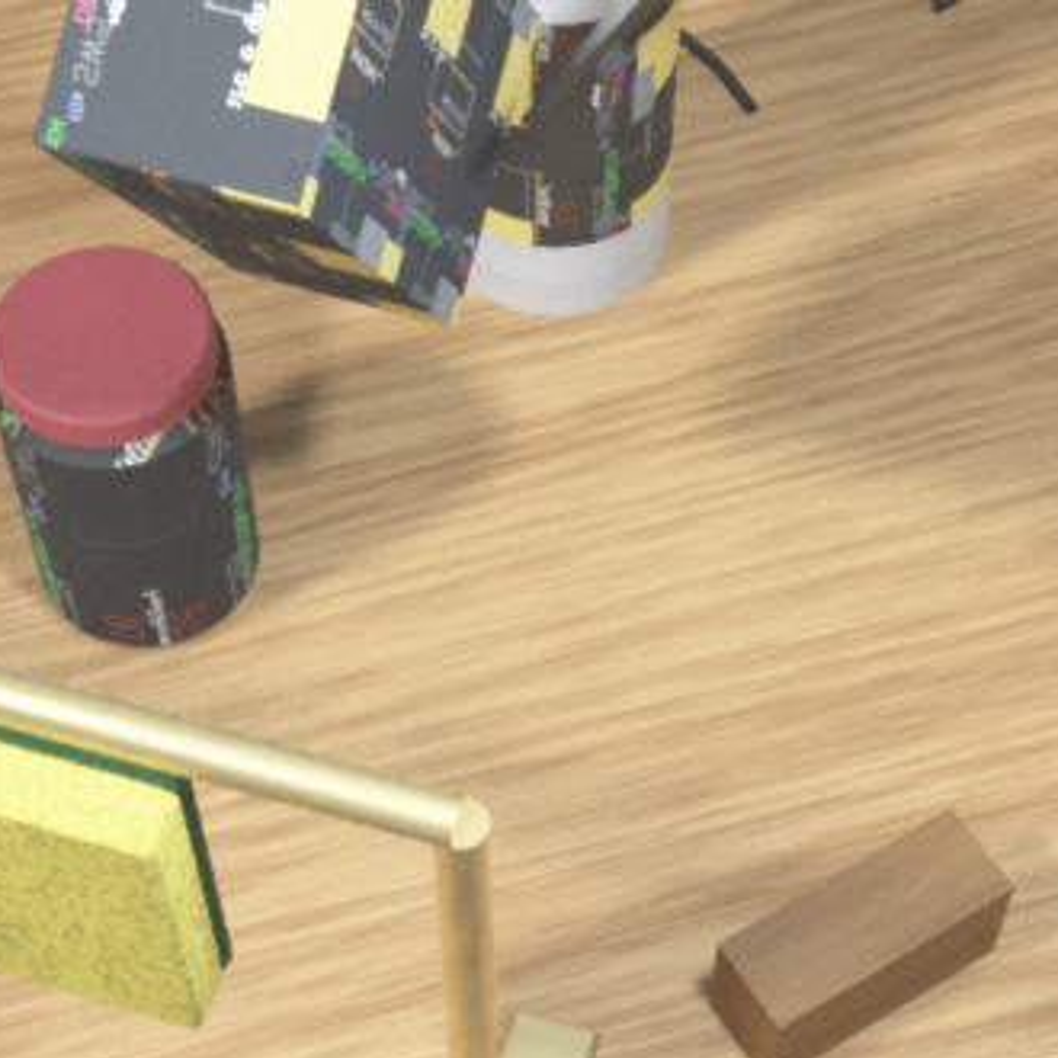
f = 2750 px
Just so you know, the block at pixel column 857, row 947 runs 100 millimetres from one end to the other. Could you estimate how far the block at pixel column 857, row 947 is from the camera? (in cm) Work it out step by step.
Actual size ≈ 10.0 cm (given)
Edge pixels: (726, 1026), (994, 862)
Size in the image = √((994 - 726)² + (1026 - 862)²) = 314 px
Distance from the camera = focal length · actual size / size in the image = 2750 · 10.0 / 314 = 87.6 cm
